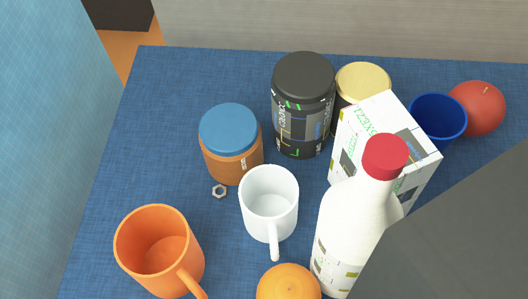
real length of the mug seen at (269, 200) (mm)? 106
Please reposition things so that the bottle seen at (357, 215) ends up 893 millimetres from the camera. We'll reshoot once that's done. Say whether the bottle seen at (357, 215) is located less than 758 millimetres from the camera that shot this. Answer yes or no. yes
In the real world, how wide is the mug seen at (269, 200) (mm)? 67
